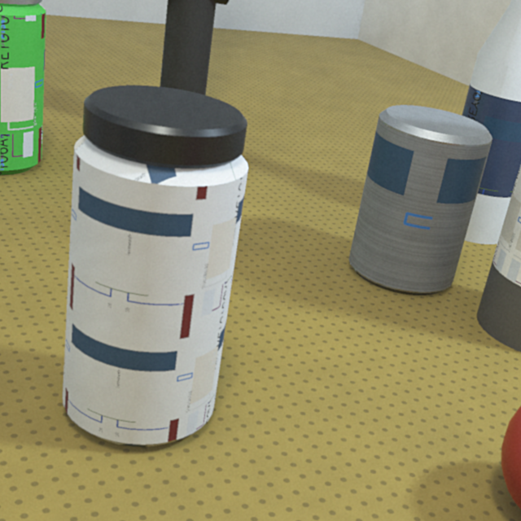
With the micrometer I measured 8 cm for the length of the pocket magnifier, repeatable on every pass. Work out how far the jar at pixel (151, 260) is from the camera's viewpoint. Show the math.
Actual span ≈ 15.0 cm
Edge pixels: (144, 446), (165, 87)
Span in the image = √((165 - 144)² + (446 - 87)²) = 360 px
Focal length ≈ 820 px
Distance = focal length · actual span / span in the image = 820 · 15.0 / 360 = 34.2 cm
